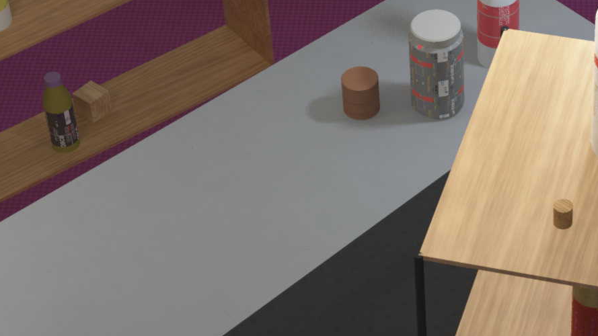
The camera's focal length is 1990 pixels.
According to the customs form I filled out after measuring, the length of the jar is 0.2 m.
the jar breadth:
0.09 m.
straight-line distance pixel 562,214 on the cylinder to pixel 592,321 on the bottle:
0.33 m.
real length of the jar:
0.2 m.
